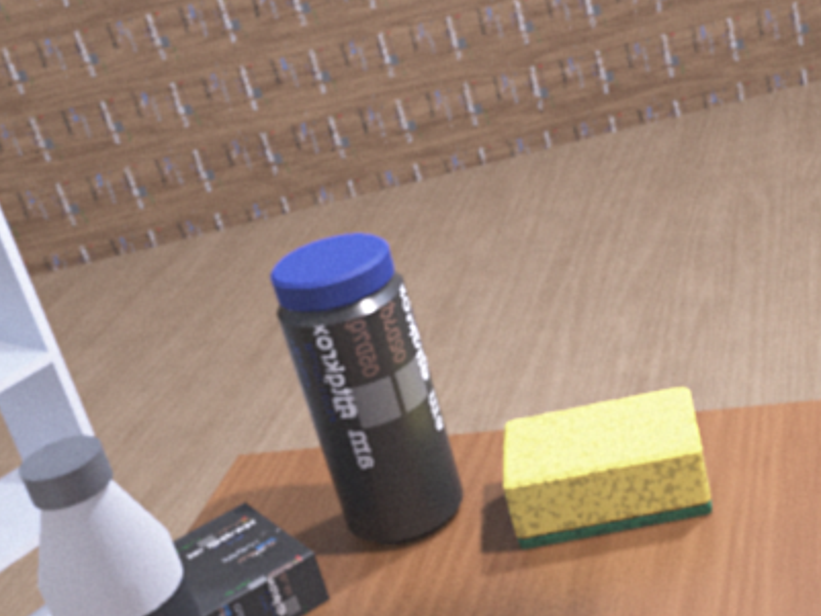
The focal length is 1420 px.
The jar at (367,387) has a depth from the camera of 65.3 cm.
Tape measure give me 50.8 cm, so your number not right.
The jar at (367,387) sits 50.8 cm from the camera.
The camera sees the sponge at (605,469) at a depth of 50.8 cm.
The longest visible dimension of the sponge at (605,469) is 7.2 cm.
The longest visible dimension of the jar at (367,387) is 11.8 cm.
